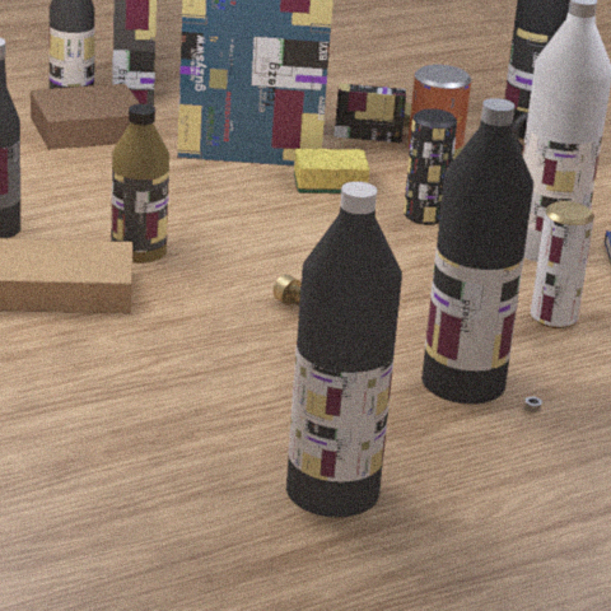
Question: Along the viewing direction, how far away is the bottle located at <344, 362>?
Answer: 1.57 metres.

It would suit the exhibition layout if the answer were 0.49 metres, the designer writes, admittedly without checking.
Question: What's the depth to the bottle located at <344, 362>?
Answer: 1.57 metres.

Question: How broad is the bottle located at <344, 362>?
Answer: 0.09 metres.

